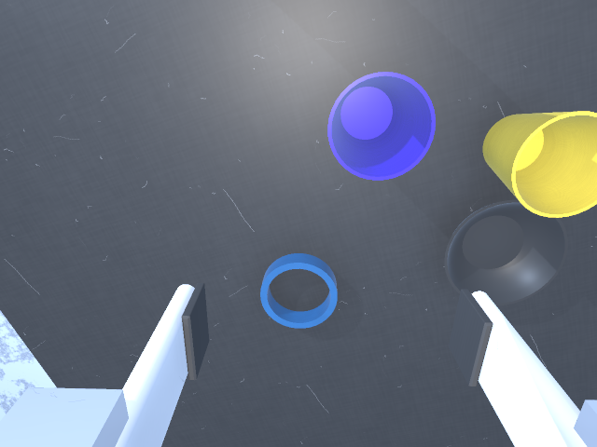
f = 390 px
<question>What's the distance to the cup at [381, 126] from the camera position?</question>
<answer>approx. 15.8 inches</answer>
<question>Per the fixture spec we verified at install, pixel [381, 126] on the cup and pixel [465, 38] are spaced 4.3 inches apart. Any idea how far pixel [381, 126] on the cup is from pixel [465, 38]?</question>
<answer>4.3 inches</answer>
